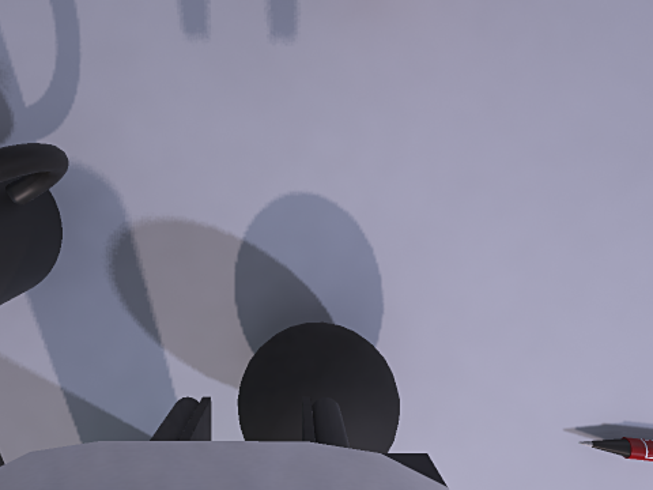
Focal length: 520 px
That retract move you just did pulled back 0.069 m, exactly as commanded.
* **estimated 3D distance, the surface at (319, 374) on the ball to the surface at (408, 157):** 0.102 m.
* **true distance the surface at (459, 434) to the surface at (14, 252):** 0.216 m.
